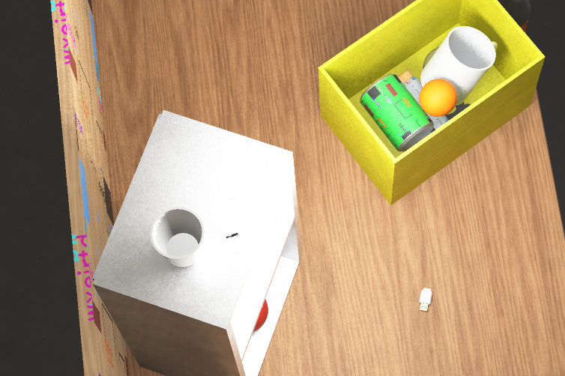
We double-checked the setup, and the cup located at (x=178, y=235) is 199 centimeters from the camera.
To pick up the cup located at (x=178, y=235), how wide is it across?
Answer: 7 centimeters
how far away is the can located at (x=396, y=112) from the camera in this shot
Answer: 240 centimeters
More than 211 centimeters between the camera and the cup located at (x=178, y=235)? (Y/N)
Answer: N
